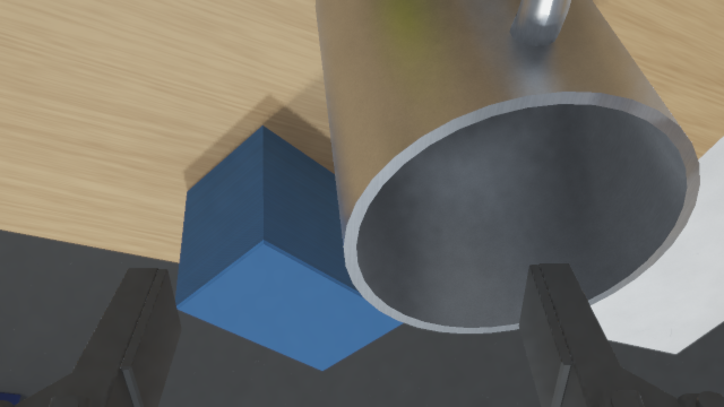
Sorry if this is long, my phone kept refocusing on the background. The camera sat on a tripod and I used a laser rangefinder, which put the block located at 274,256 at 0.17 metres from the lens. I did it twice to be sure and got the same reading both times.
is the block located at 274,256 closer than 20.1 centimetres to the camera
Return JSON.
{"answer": true}
